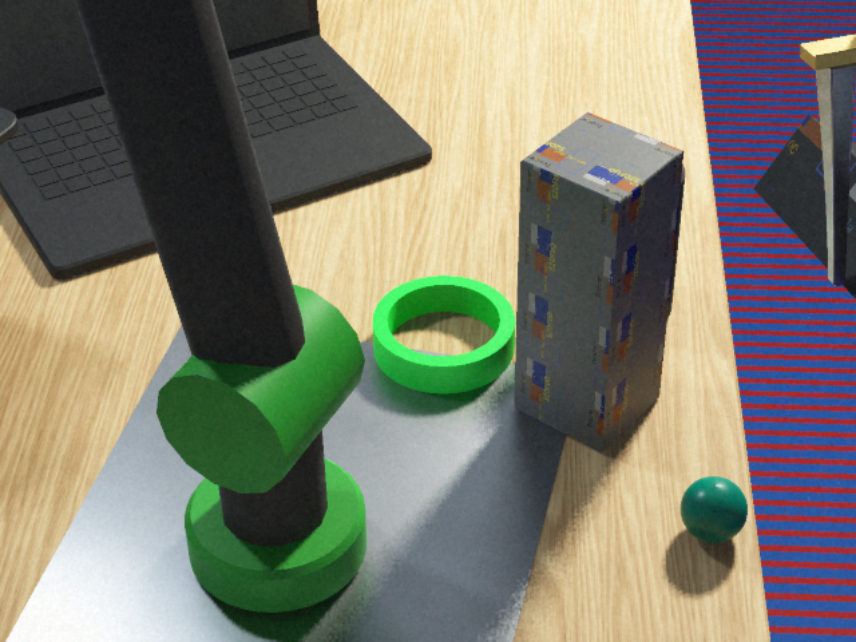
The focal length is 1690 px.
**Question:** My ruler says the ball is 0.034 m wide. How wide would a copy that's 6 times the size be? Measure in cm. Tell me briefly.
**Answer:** That comes to 20.4 centimetres.

